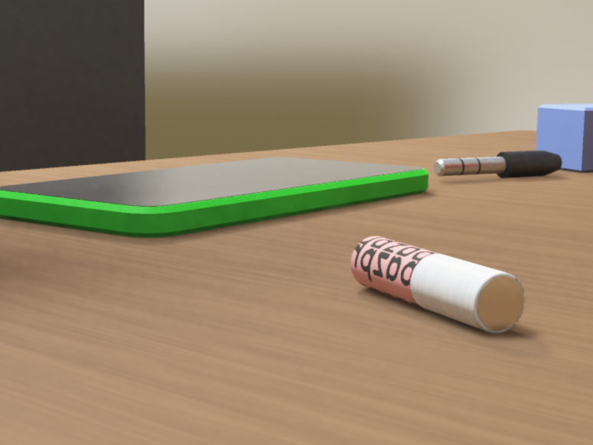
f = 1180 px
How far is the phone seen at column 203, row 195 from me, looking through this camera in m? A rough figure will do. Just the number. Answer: 0.32
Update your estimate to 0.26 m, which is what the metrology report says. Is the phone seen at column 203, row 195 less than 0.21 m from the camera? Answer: no
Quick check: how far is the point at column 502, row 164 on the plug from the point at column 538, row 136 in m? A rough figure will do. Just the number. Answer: 0.04
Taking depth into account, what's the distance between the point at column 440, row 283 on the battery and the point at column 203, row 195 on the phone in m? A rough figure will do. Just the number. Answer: 0.1
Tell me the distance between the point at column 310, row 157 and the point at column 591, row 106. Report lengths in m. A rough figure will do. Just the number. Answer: 0.1
